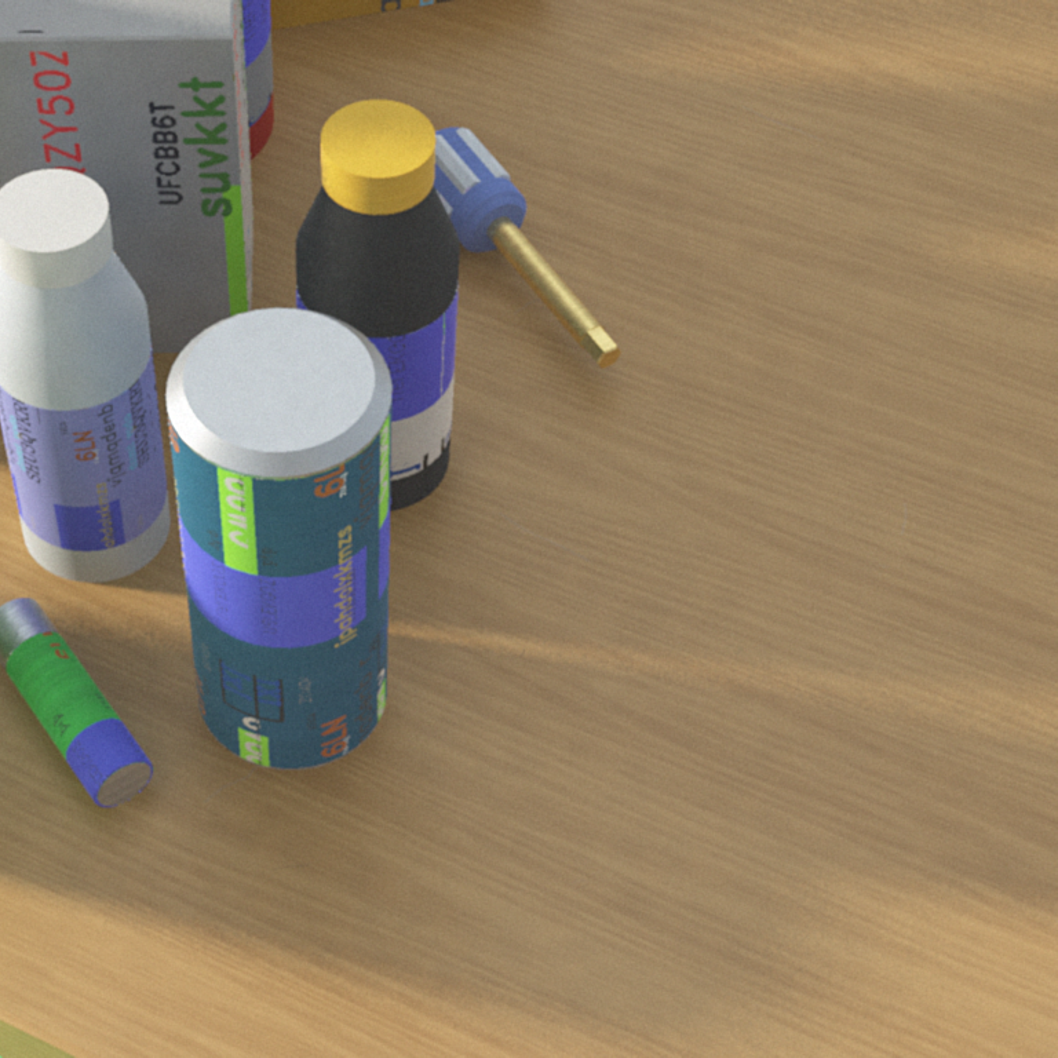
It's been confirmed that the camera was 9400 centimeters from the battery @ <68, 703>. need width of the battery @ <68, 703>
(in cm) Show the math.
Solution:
9400 centimeters can't be right, so I'll go by the picture.
Distance ~ 60.0 cm
Edge pixels: (40, 720), (94, 682)
Apparent size = sqrt((94 - 40)**2 + (720 - 682)**2) = 66 px
Focal length ~ 2200 px
Real size = distance * apparent size / focal length = 60.0 * 66 / 2200 = 1.8 cm
